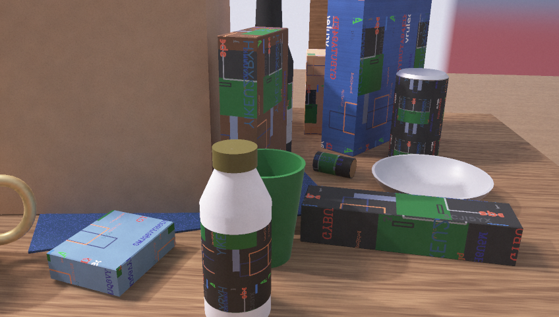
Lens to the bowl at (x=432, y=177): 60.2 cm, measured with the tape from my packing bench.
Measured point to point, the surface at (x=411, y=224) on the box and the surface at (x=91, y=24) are 34.8 cm apart.
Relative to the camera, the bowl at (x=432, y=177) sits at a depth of 60.2 cm.
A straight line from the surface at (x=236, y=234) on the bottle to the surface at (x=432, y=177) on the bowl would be 35.9 cm long.
